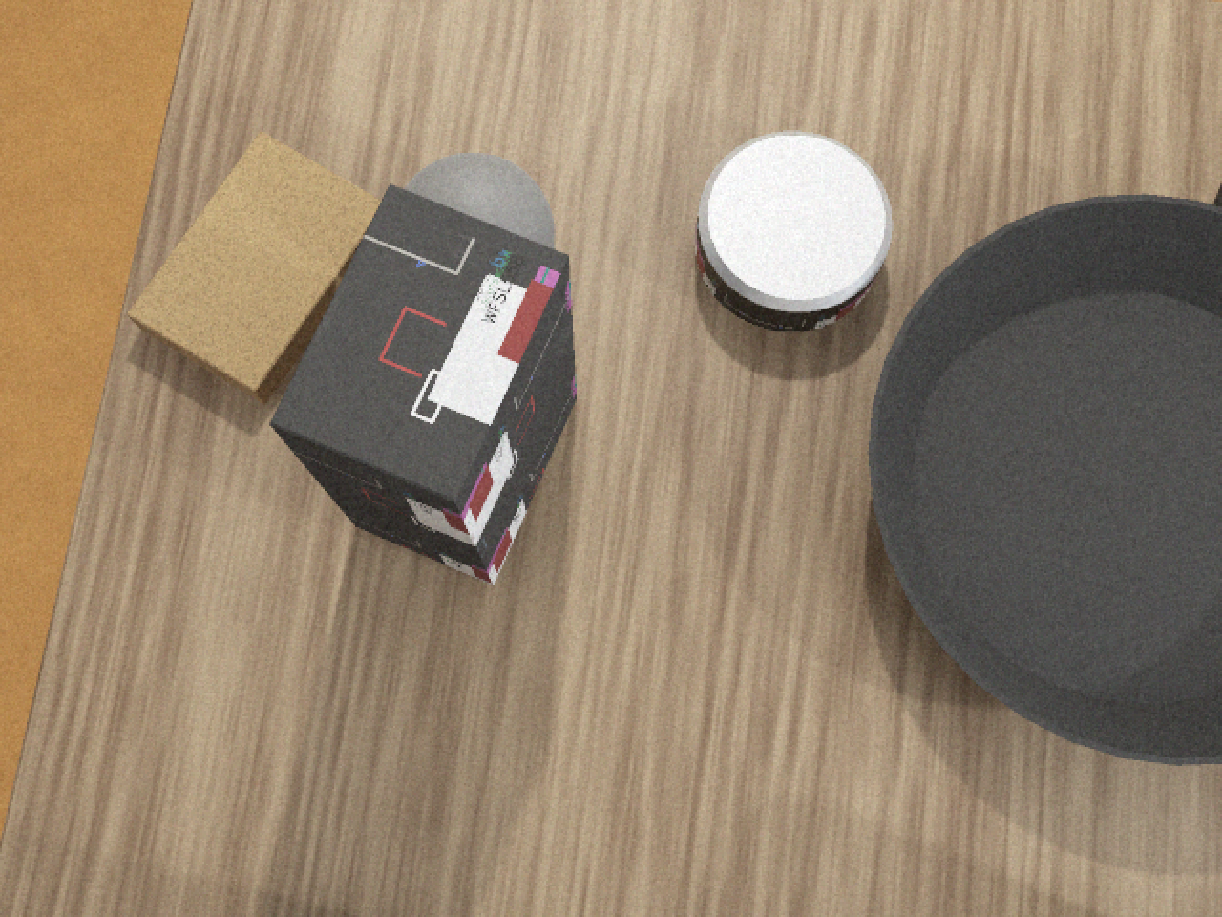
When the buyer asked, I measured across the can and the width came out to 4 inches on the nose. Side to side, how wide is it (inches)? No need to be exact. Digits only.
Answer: 4
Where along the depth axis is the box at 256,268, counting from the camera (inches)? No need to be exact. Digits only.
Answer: 30
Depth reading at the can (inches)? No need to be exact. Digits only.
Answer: 29
